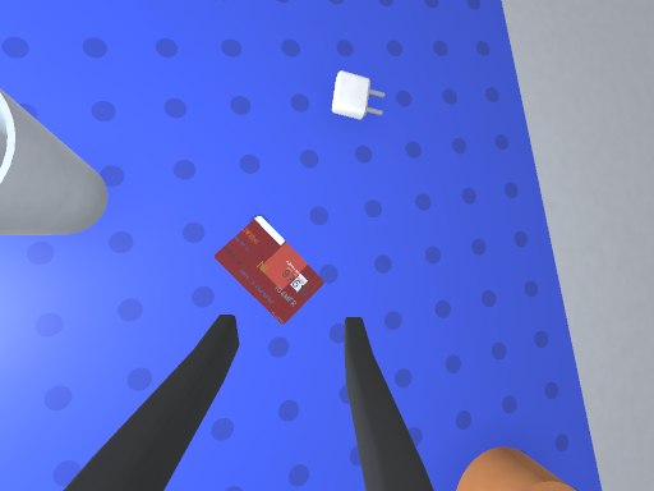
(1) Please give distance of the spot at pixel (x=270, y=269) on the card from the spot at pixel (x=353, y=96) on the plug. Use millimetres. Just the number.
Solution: 179
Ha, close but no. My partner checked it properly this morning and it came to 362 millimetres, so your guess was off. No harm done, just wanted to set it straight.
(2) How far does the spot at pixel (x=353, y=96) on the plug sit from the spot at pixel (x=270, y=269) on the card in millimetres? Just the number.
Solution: 362
